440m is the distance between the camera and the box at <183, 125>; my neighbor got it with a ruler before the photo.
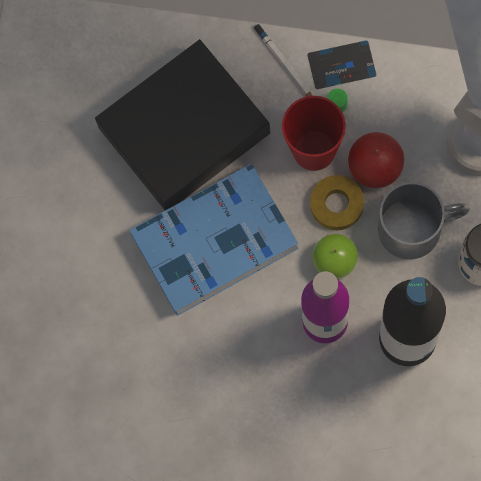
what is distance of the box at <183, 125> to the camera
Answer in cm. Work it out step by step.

440m can't be right, so I'll go by the picture.
True span ≈ 18.0 cm
Endpoints: (129, 165), (237, 83)
Apparent span = √((237 - 129)² + (165 - 83)²) = 136 px
Focal length ≈ 1790 px
Depth = focal length · true span / apparent span = 1790 · 18.0 / 136 = 236.9 cm
